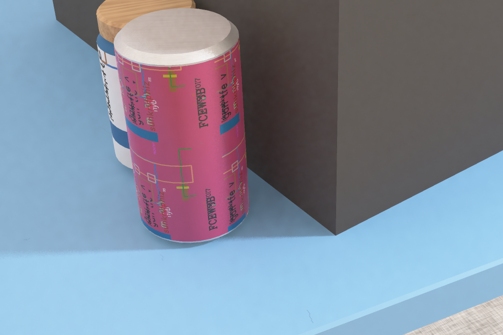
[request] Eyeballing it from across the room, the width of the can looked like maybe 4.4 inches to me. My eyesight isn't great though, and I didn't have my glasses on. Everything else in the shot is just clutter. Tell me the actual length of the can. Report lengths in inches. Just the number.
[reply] 5.2
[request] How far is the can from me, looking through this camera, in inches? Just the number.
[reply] 16.6
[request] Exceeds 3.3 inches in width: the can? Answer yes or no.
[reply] no
